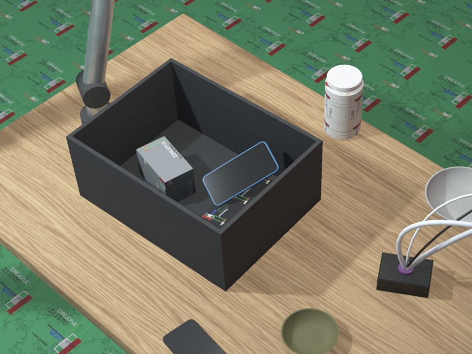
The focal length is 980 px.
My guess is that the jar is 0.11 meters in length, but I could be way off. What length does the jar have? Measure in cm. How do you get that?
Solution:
Depth ≈ 208.2 cm
Endpoints: (342, 139), (344, 65)
Size in pixels = √((344 − 342)² + (139 − 65)²) = 74 px
Real size = depth × size in pixels / focal length = 208.2 × 74 / 980 = 15.7 cm
